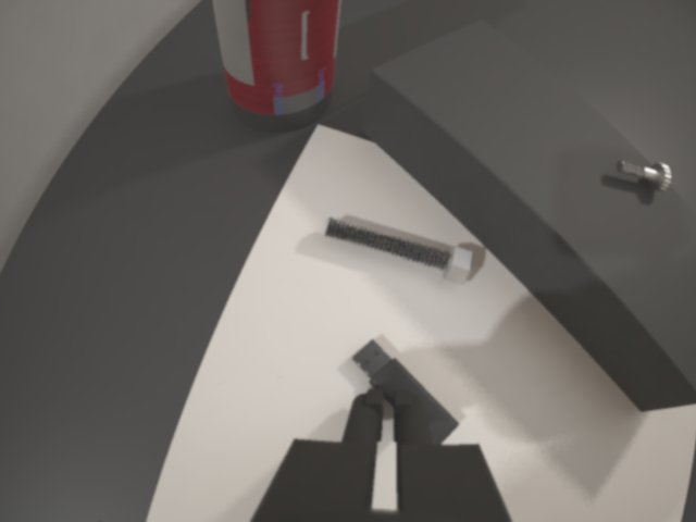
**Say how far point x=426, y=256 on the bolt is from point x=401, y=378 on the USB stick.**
Just about 5.5 centimeters.

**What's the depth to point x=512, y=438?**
I'd estimate 15.9 centimeters.

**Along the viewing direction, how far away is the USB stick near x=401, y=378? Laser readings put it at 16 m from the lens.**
I think there's been a mix-up: it looks like 16 centimeters, not 16 m.

